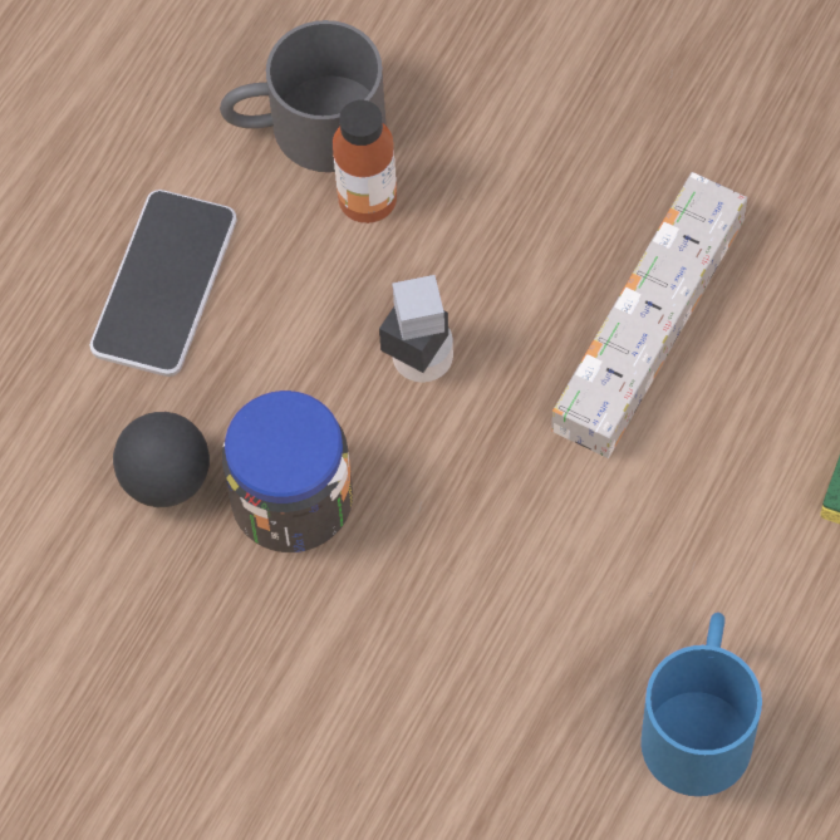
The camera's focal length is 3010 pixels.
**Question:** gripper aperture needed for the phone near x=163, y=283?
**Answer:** 0.07 m

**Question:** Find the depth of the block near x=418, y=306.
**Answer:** 2.07 m

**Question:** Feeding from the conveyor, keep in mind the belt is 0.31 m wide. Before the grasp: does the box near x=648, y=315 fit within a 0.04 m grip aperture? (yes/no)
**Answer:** no

